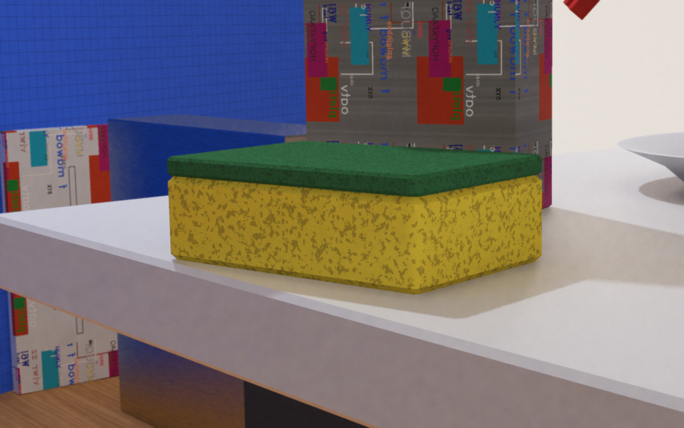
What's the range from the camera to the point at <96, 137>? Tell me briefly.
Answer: Close to 3615 mm.
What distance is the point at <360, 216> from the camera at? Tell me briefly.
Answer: Roughly 361 mm.
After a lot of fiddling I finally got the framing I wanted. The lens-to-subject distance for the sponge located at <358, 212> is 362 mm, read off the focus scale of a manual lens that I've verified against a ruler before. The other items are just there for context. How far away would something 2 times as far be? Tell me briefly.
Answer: It works out to 724 mm.
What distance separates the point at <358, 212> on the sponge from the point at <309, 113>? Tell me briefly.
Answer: Straight line: 167 mm.
